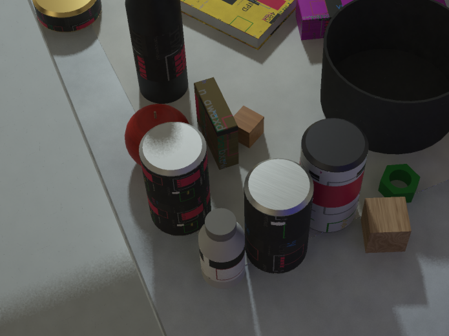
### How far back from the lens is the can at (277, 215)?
29.7 in

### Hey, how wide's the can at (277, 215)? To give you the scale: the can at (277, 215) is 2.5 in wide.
2.5 in

